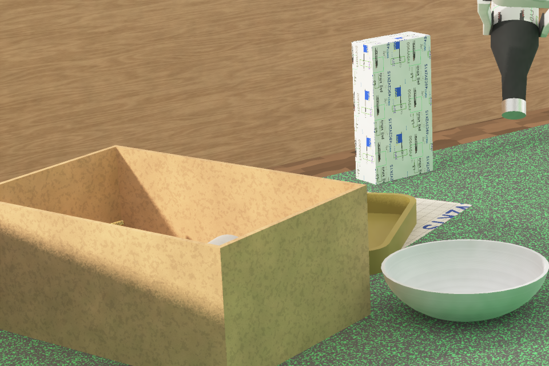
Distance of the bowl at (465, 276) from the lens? 4.6 ft
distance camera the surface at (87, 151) 14.9 ft
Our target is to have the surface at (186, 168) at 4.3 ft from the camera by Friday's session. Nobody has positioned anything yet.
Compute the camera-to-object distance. 4.7 ft
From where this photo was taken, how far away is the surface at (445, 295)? 4.2 ft
